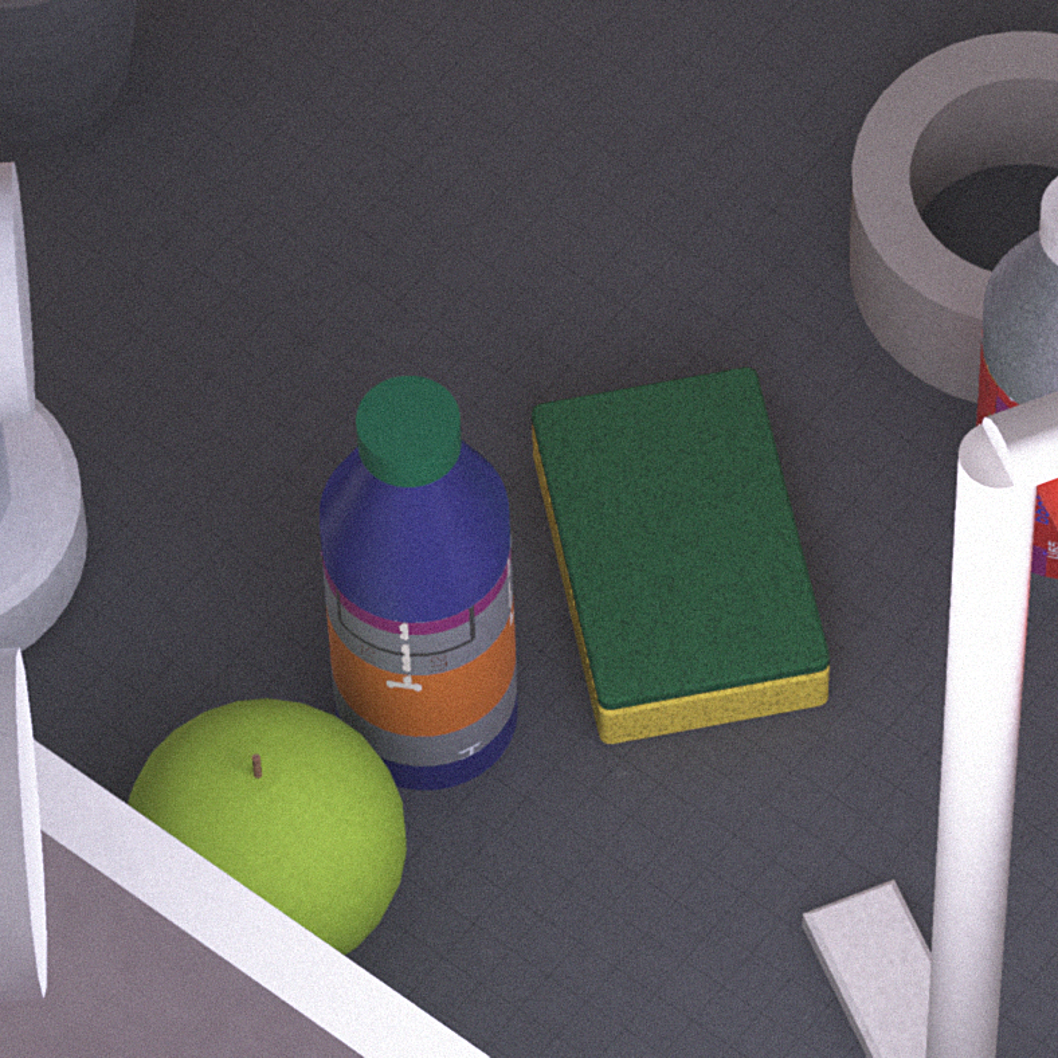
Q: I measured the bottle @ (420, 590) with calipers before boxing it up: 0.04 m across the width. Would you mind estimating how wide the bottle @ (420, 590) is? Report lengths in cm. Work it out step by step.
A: Real size = 4.0 cm, as given
There's nothing to calculate: the width is 4.0 cm.
